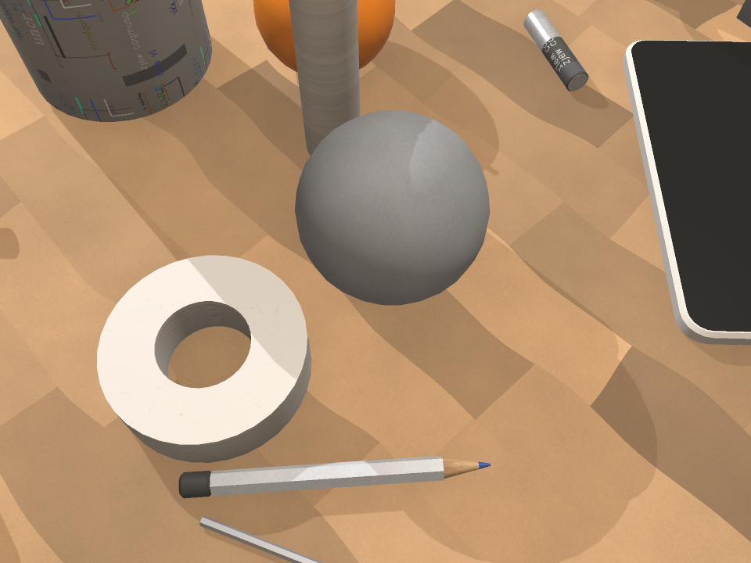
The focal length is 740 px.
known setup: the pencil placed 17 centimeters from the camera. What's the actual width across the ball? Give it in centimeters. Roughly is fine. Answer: 5
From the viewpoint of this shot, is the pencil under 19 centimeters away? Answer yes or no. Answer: yes
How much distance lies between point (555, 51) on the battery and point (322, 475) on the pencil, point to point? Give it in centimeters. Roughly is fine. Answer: 15
